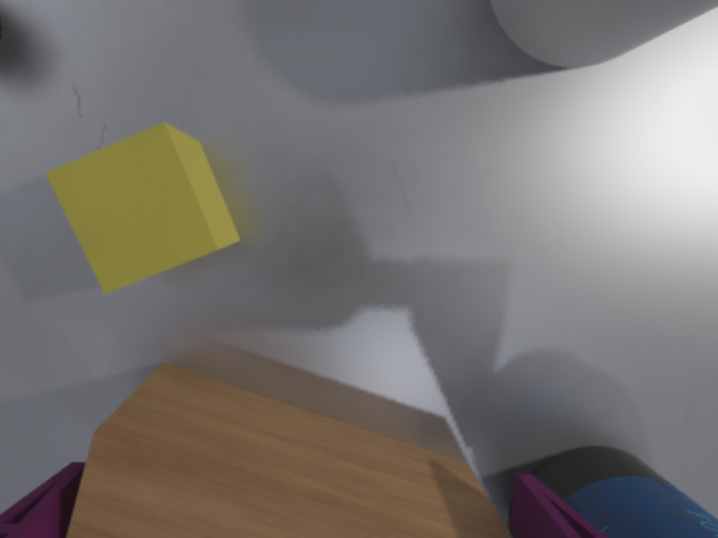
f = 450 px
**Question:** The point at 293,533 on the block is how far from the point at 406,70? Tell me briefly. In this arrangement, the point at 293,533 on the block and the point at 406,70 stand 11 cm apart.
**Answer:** It comes to 11 cm.

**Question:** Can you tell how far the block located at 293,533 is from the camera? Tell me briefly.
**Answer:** 8.7 cm from the camera.

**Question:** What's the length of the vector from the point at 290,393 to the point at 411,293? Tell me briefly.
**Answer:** I get 4.5 cm.

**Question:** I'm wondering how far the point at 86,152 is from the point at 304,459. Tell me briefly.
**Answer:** I get 9.5 cm.

